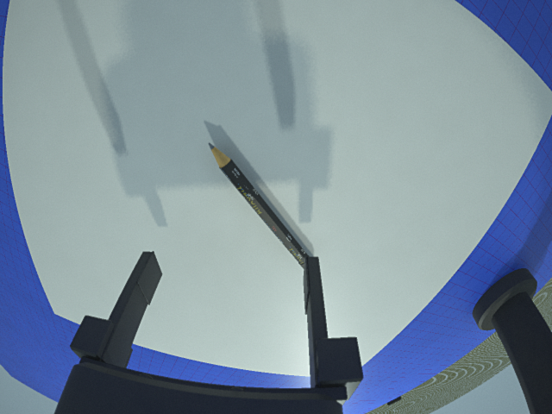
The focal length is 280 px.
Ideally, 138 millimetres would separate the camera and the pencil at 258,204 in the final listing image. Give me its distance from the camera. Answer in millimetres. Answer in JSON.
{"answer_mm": 159}
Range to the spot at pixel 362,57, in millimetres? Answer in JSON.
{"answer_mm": 123}
